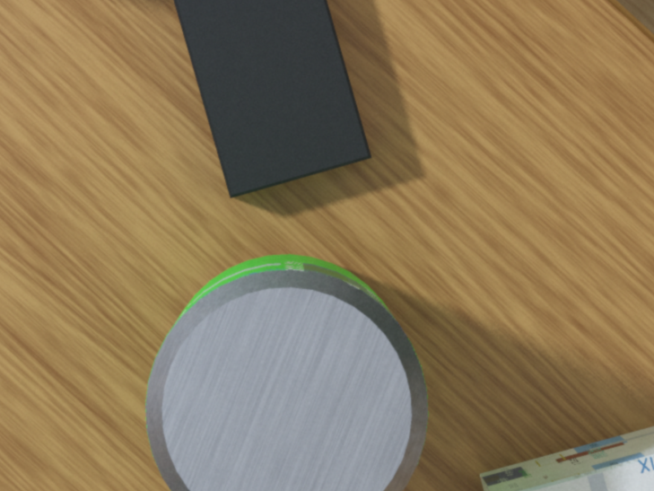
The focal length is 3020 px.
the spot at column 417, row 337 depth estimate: 824 mm
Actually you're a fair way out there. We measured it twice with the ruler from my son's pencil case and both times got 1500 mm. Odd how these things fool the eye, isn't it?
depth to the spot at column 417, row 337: 1500 mm
